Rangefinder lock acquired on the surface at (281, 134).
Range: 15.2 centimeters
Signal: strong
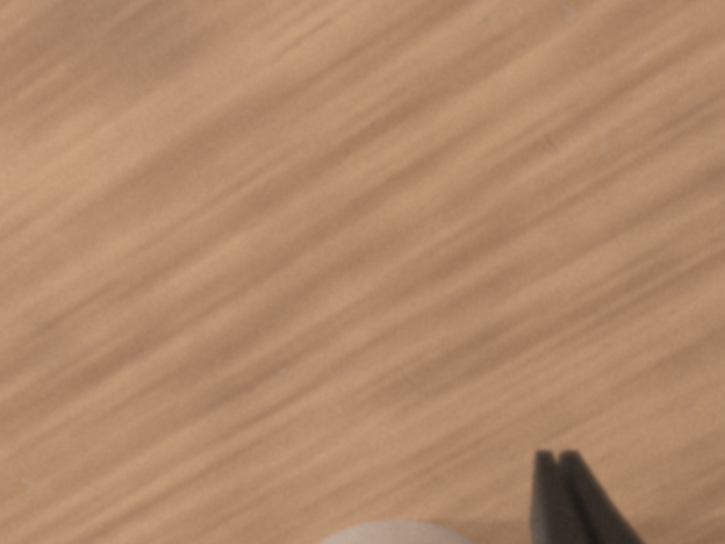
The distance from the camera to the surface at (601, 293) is 15.6 centimeters.
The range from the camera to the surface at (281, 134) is 15.2 centimeters.
